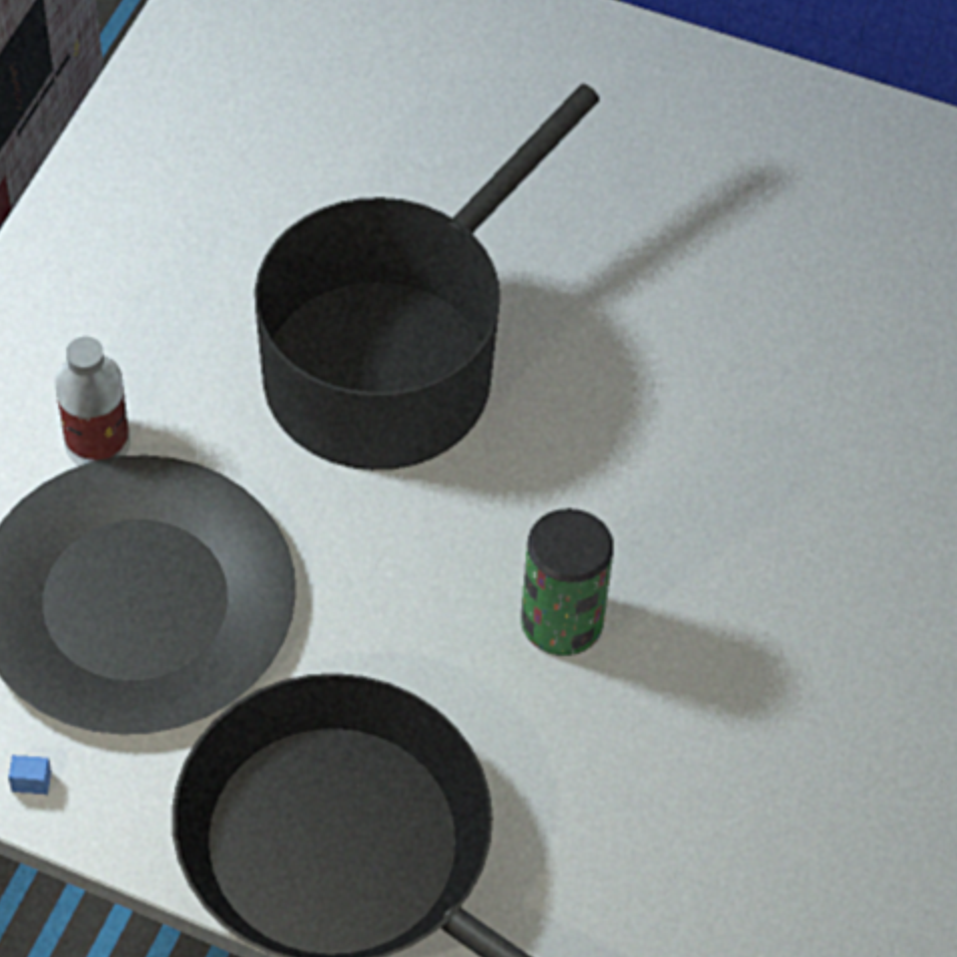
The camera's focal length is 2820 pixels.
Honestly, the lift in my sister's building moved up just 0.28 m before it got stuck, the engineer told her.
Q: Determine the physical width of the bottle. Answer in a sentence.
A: Width-wise, the bottle comes in at 0.05 m.
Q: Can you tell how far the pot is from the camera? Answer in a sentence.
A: The pot sits 2.41 m from the camera.
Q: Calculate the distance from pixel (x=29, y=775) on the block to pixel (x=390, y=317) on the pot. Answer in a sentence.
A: Pixel (x=29, y=775) on the block and pixel (x=390, y=317) on the pot are 0.53 m apart.
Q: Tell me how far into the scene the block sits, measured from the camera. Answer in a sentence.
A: In camera coordinates, the block has a depth of 2.15 m.
